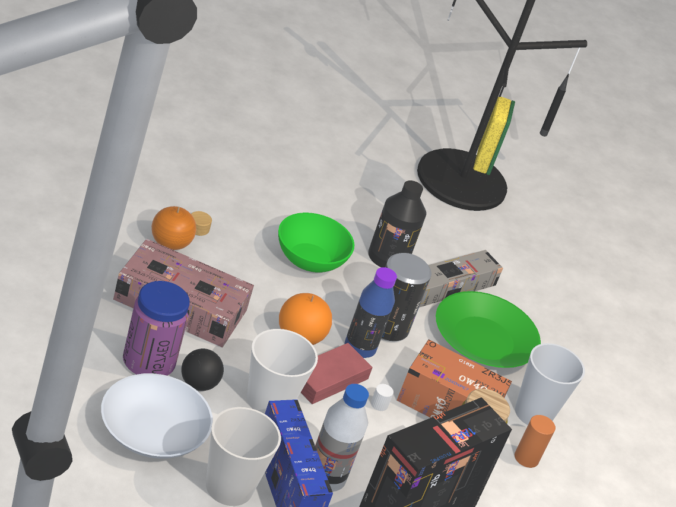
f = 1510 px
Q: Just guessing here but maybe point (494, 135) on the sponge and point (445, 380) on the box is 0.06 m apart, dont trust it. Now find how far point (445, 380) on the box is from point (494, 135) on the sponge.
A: 0.41 m
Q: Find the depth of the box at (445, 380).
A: 2.07 m
